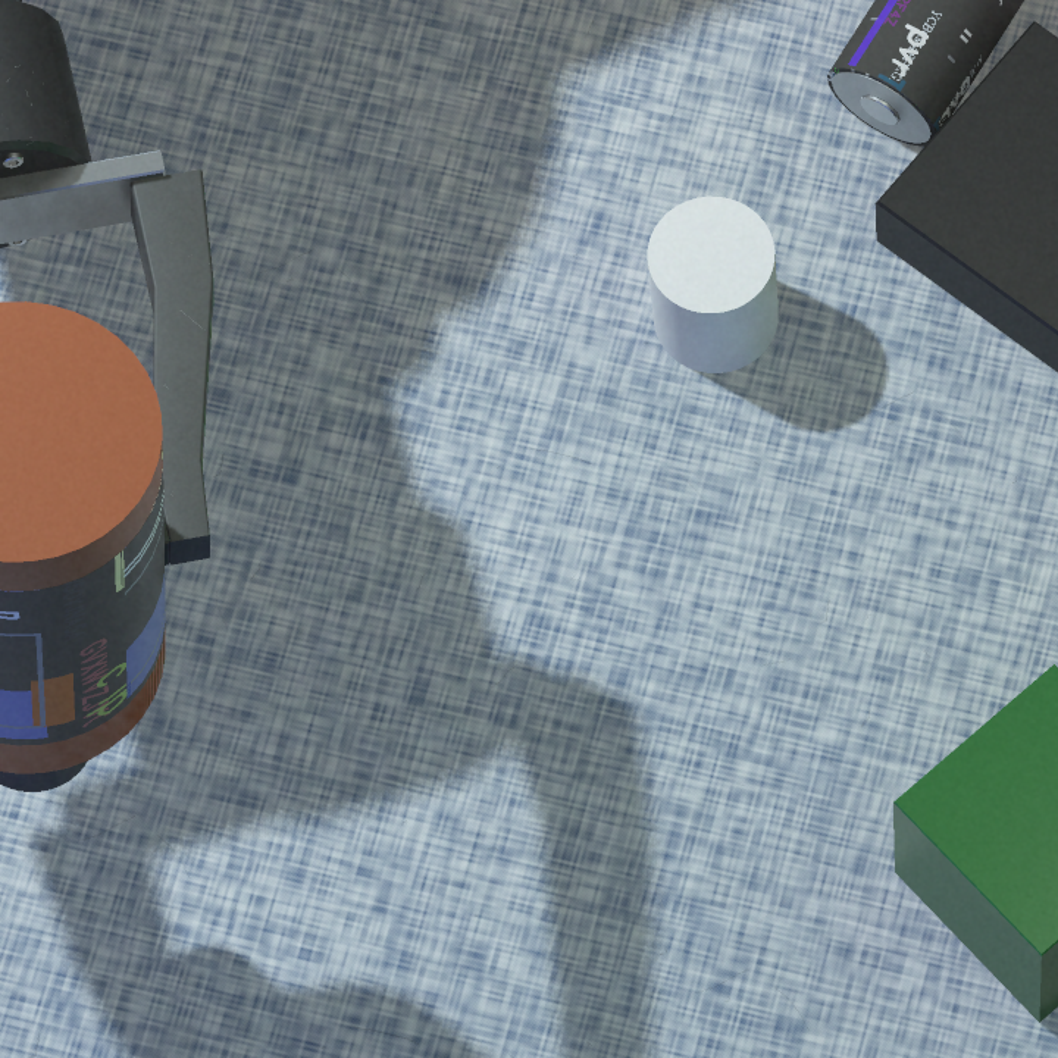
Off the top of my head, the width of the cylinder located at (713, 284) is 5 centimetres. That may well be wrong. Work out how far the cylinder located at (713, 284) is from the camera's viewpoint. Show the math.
Physical size ≈ 3.2 cm
Opposite edges: (651, 288), (777, 281)
Size in the image = √((777 − 651)² + (288 − 281)²) = 126 px
Focal length ≈ 7430 px
Depth = focal length × physical size ÷ size in the image = 7430 × 3.2 ÷ 126 = 188.7 cm
